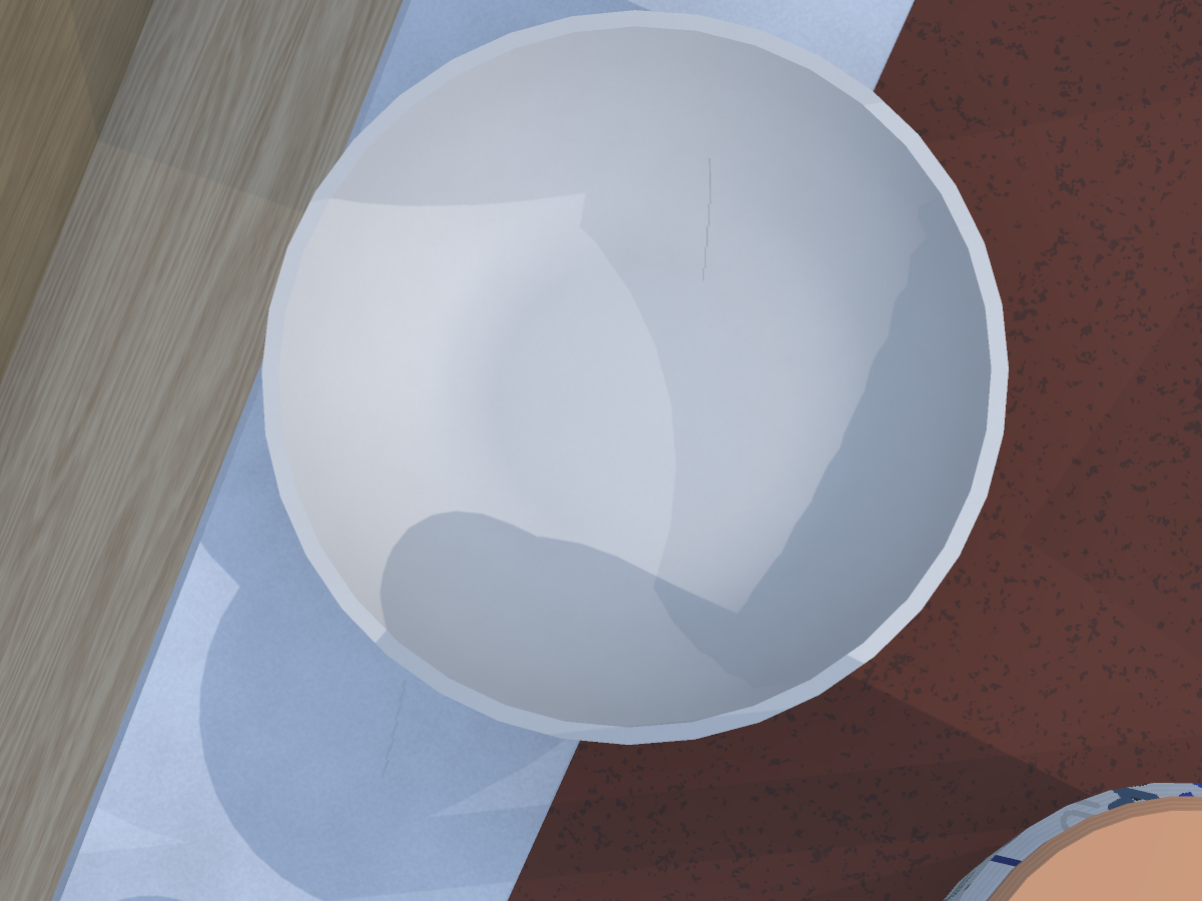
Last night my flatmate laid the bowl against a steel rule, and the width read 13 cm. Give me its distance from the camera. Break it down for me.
Physical size ≈ 13.0 cm (your figure)
Edge pixels: (372, 639), (896, 115)
Size in the image = sqrt((896 - 372)^2 + (639 - 115)^2) = 741 px
Focal length ≈ 3080 px
Depth = focal length * physical size / size in the image = 3080 * 13.0 / 741 = 54.0 cm
